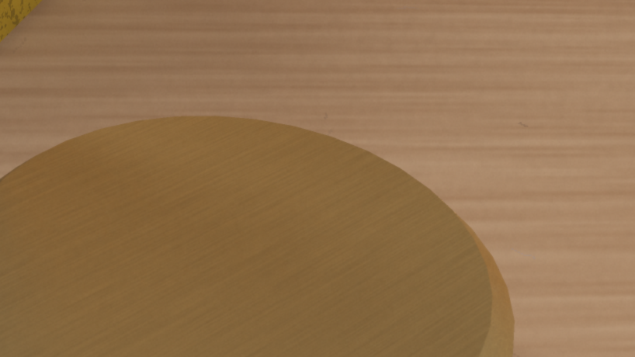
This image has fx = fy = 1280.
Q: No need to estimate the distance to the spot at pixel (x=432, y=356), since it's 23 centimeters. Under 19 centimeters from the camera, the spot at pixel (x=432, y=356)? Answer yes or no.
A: no
